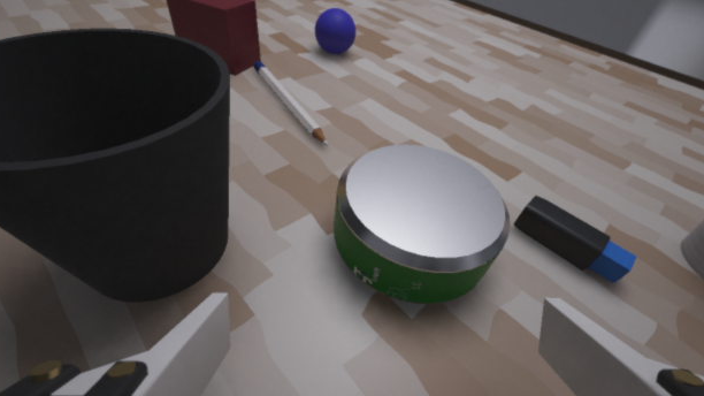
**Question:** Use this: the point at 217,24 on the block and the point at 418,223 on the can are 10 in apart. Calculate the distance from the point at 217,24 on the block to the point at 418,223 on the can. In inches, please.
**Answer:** 10 in

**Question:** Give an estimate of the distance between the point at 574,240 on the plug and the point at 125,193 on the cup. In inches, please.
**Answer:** 8 in

